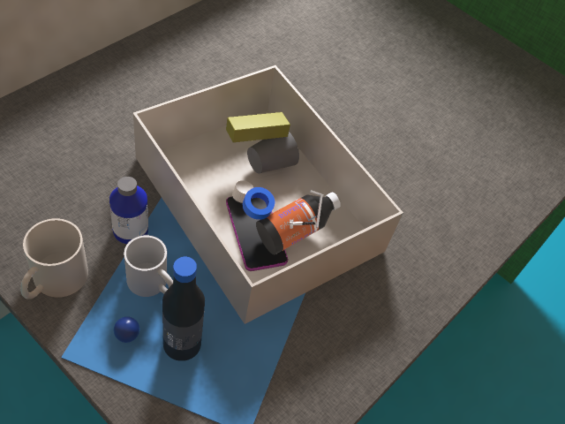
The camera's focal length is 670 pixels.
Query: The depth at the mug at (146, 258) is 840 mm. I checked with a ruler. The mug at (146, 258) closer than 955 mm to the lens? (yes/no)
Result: yes
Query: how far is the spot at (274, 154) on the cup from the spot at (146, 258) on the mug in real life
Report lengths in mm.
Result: 227 mm
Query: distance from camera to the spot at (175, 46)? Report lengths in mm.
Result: 1106 mm
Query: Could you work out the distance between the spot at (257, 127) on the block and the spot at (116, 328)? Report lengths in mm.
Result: 323 mm
